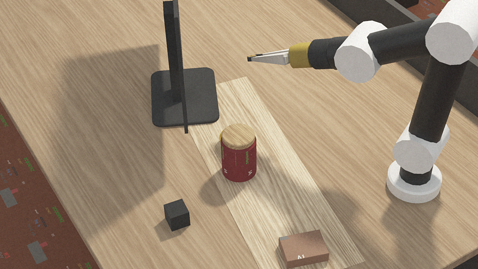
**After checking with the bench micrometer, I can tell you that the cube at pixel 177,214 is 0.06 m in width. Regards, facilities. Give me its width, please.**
0.06 m

